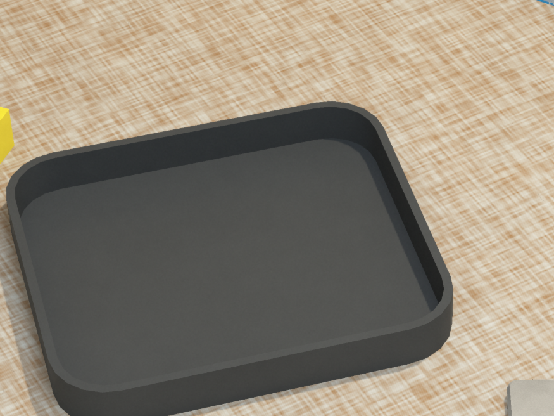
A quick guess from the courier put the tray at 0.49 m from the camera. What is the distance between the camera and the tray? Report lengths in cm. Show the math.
Real size ~ 29.3 cm
Edges: (29, 301), (423, 216)
Size in pixels = sqrt((423 - 29)**2 + (301 - 216)**2) = 403 px
Focal length ~ 2290 px
Distance from the camera = focal length * real size / size in pixels = 2290 * 29.3 / 403 = 166.5 cm
